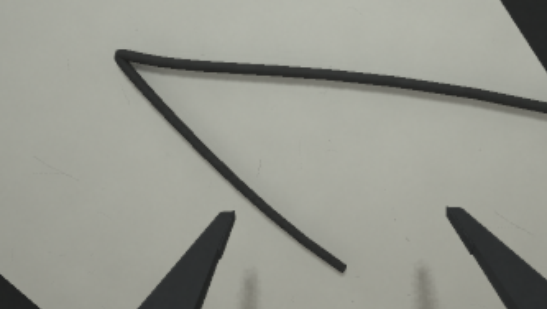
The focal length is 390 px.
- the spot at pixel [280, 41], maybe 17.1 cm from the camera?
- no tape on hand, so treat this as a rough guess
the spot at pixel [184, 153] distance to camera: 22.2 cm.
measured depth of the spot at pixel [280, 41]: 19.1 cm.
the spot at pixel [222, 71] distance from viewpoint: 19.6 cm.
